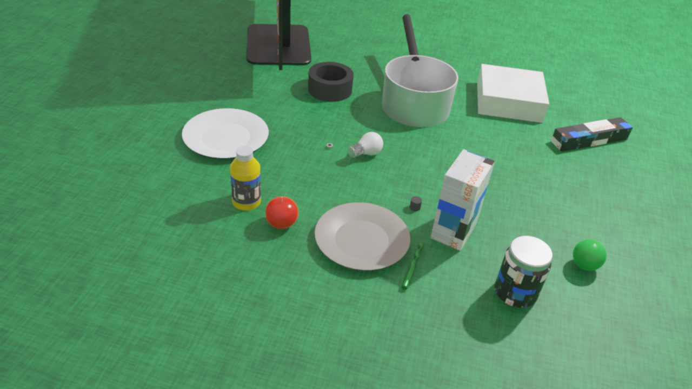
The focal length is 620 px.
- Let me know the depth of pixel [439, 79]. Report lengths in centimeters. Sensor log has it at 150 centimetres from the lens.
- 150 cm.
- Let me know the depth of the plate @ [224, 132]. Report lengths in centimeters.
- 134.7 cm.
